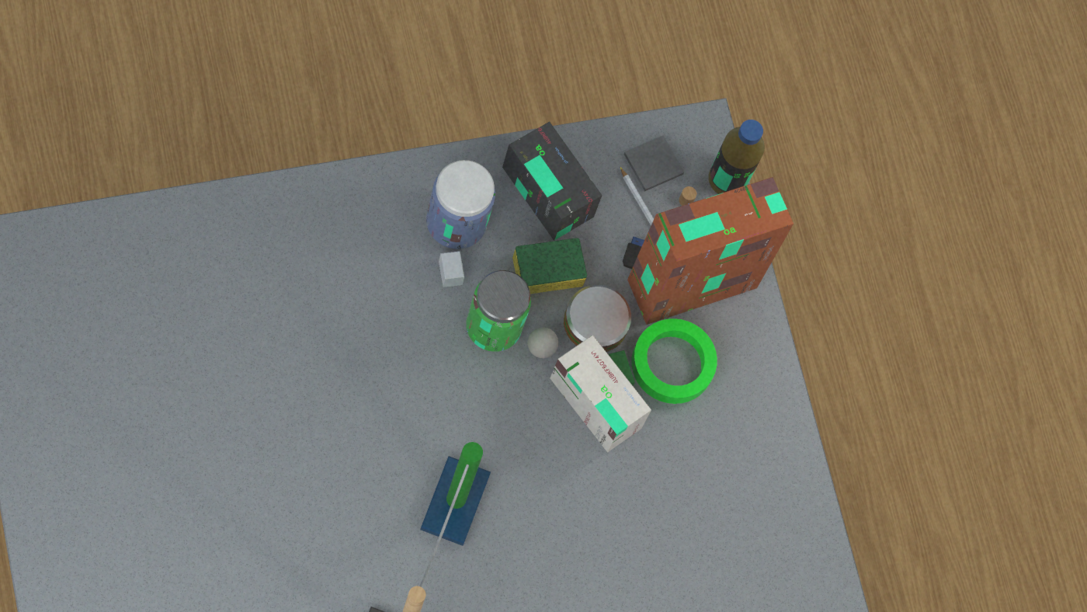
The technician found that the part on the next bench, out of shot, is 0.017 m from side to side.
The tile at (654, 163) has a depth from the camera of 3.54 m.
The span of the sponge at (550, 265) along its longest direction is 0.09 m.
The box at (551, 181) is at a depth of 3.44 m.
